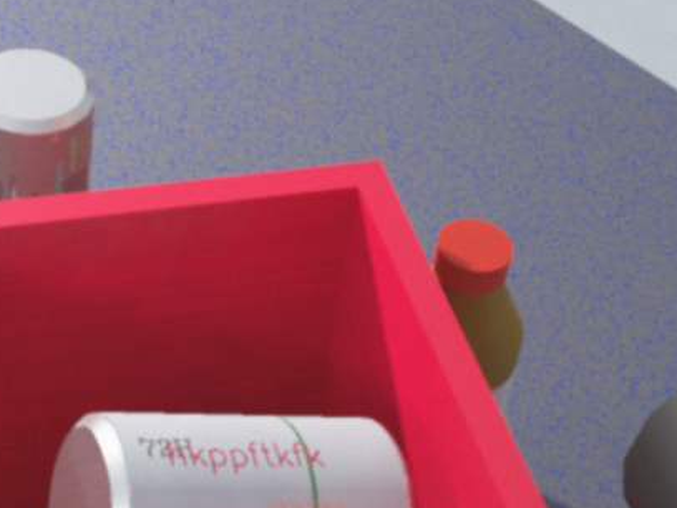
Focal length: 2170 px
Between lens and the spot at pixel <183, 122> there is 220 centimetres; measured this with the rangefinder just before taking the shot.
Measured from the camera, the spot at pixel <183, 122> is 220 centimetres away.
